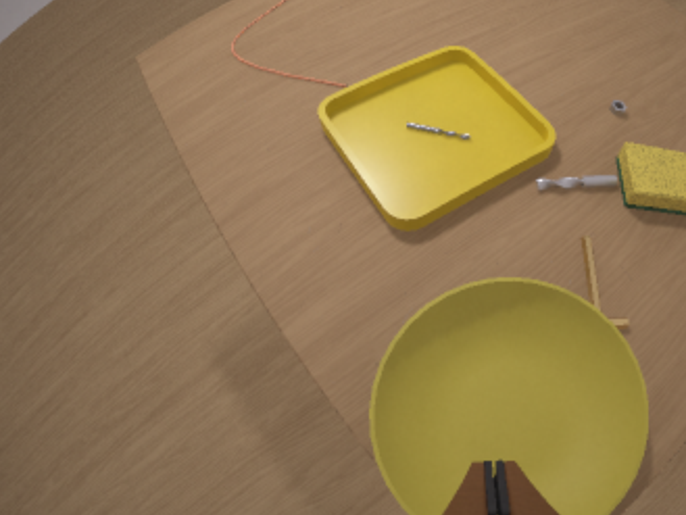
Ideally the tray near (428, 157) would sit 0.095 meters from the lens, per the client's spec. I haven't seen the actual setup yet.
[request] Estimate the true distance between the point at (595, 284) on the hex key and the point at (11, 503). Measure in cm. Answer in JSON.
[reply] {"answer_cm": 208.4}
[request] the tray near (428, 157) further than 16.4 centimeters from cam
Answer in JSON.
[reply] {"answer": true}
